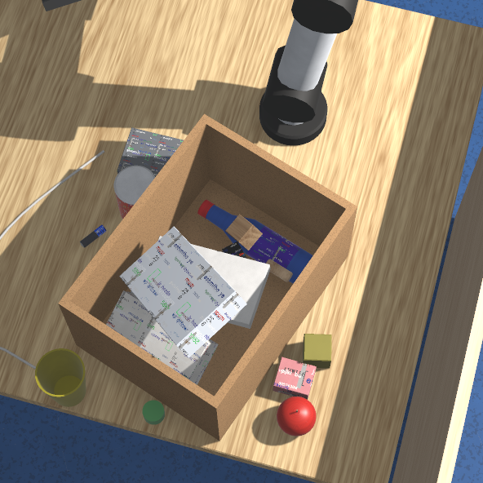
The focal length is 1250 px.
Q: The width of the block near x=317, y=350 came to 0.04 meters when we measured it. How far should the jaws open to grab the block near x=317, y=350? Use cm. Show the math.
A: Real size ≈ 4.0 cm (given)
So the width is 4.0 cm.
